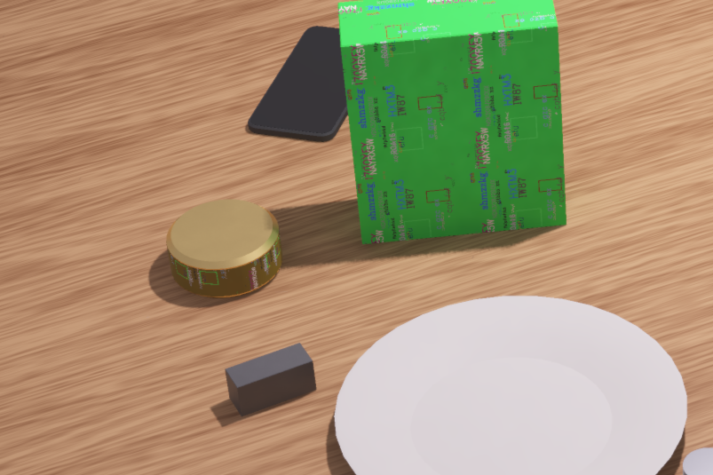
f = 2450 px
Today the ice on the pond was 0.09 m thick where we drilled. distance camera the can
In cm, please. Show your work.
True span ~ 8.4 cm
Edges: (168, 258), (280, 239)
Span in pixels = sqrt((280 - 168)**2 + (258 - 239)**2) = 114 px
Depth = focal length * true span / span in pixels = 2450 * 8.4 / 114 = 180.5 cm
